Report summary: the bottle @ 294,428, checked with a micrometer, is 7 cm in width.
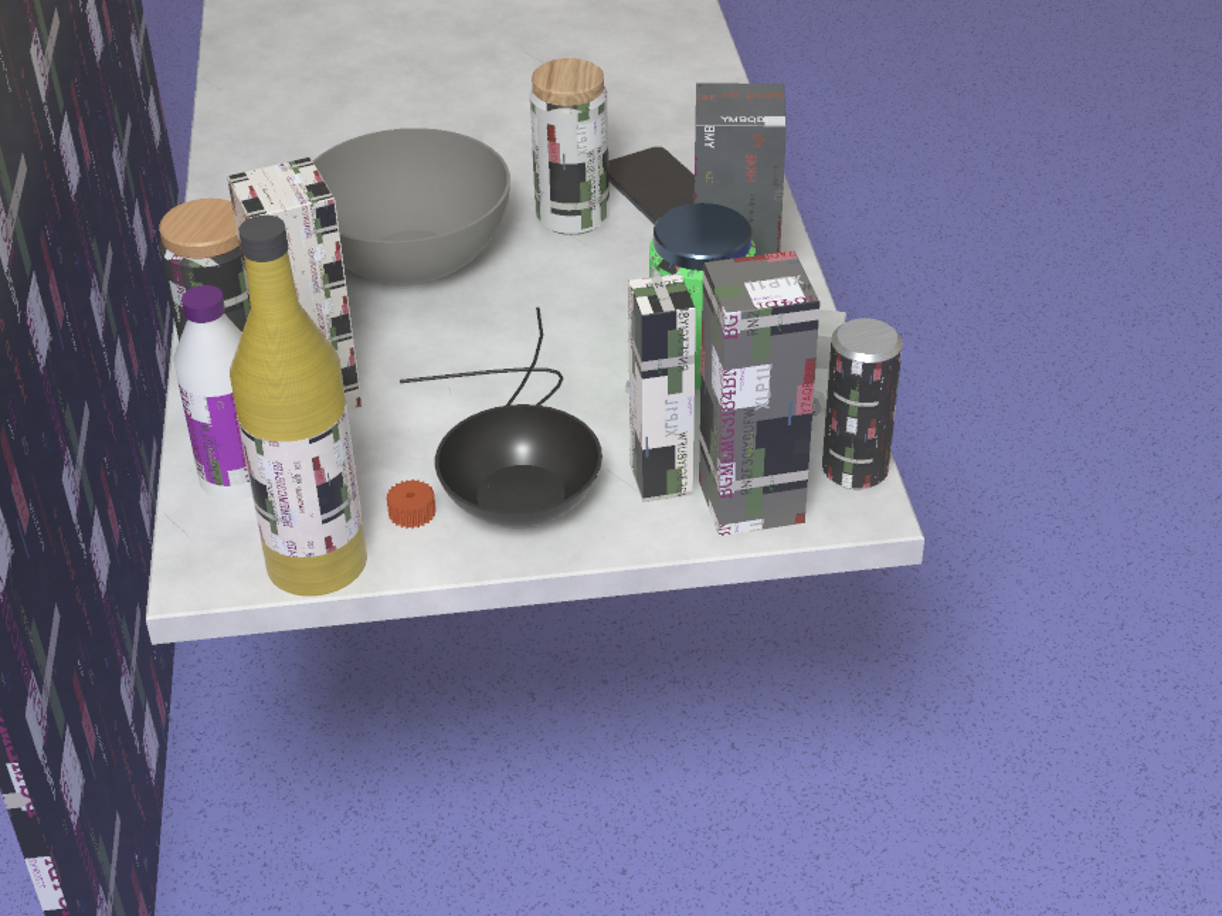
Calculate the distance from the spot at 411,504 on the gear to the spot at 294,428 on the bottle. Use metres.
Approx. 0.17 m
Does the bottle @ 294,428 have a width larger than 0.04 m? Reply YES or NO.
YES
